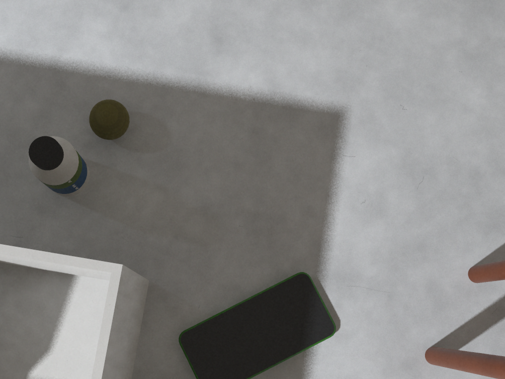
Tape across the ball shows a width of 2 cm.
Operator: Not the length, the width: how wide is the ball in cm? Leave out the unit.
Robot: 2
